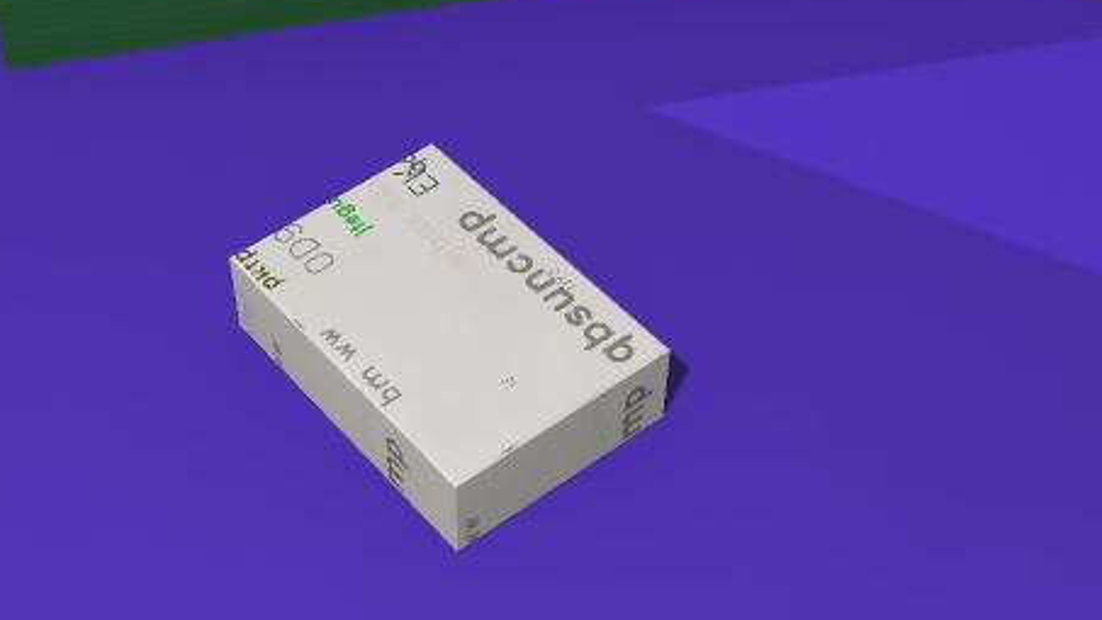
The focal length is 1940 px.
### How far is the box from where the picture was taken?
47 centimetres

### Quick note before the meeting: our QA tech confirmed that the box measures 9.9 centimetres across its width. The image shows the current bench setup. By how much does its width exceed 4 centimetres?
5.9 centimetres

